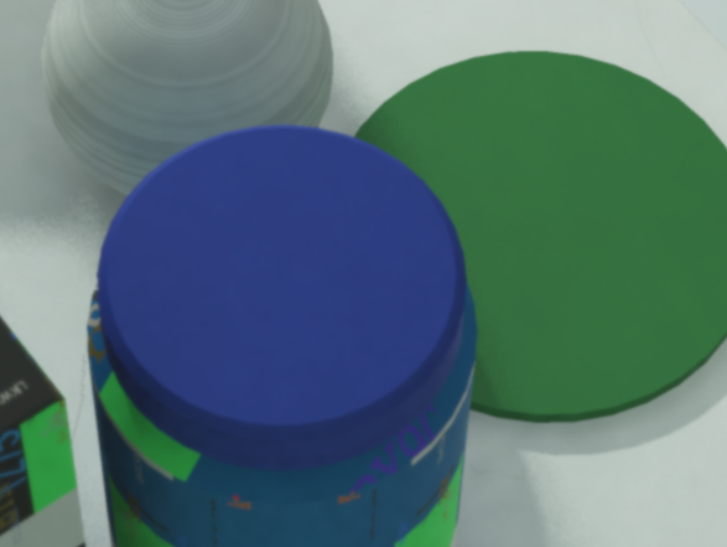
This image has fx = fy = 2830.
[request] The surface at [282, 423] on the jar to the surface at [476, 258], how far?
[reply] 175 mm
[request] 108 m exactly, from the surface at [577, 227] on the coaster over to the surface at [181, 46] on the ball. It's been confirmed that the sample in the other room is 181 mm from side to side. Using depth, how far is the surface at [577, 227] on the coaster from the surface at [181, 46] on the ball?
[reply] That 108 m doesn't fit this picture. I'd estimate 108 mm.
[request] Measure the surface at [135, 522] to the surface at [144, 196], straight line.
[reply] 66 mm
